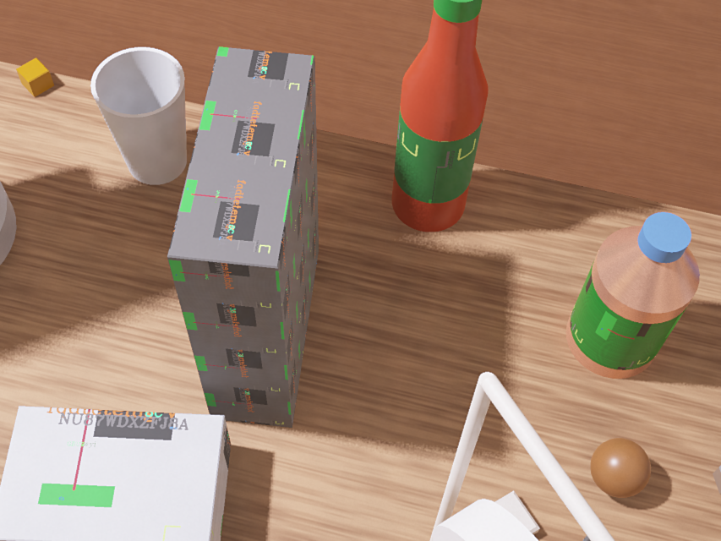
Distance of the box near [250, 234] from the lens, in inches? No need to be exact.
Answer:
21
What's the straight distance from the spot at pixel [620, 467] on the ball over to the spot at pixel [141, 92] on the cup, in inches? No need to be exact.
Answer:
18
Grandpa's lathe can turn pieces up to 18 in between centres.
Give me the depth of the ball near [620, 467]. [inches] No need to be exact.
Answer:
26
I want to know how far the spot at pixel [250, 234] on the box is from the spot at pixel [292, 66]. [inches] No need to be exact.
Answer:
5
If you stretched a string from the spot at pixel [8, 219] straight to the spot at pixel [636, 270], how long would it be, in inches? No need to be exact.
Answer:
18
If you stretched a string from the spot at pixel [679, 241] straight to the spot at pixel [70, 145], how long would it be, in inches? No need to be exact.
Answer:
20
